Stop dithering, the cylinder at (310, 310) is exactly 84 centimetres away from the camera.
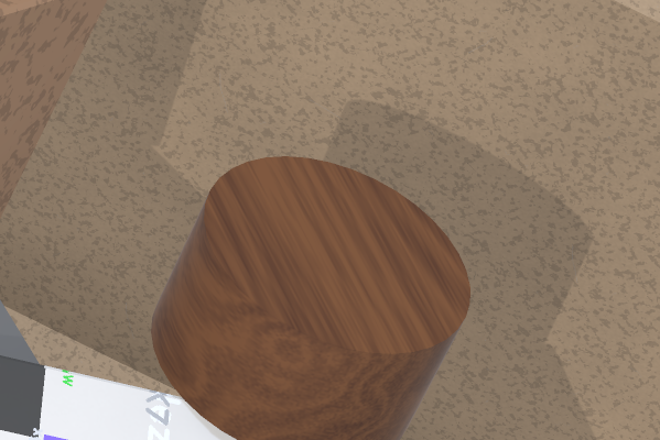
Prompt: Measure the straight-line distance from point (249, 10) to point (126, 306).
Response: As the crow flies, point (249, 10) to point (126, 306) is 10.1 centimetres.

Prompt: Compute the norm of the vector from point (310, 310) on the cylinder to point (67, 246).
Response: From point (310, 310) on the cylinder to point (67, 246) it is 15.5 centimetres.

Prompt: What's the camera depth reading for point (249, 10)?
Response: The camera is separated from point (249, 10) by 91.5 centimetres.

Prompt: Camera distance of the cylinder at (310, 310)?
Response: The range from the camera to the cylinder at (310, 310) is 84 centimetres.

